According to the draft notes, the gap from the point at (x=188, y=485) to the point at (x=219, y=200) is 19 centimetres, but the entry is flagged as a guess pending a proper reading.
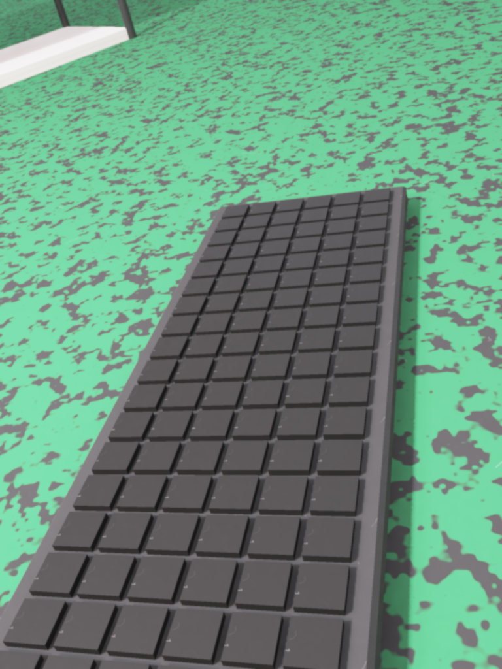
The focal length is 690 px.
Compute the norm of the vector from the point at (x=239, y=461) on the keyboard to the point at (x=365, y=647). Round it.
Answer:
9 centimetres
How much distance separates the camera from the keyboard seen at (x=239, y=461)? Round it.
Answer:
27 centimetres
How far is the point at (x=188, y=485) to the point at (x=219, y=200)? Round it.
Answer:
31 centimetres
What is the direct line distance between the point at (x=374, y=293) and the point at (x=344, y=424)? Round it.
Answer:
10 centimetres
